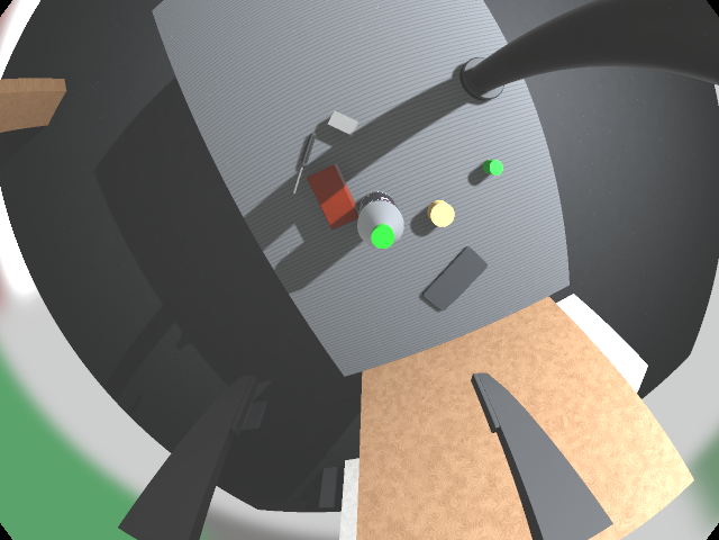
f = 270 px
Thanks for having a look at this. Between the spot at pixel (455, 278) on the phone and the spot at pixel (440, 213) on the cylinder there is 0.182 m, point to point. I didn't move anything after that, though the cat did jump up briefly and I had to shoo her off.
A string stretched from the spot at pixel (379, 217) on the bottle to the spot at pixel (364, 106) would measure 0.283 m.
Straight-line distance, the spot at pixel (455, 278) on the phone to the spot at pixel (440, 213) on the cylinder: 0.182 m.
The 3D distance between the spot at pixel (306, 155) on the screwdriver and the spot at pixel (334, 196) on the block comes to 0.115 m.
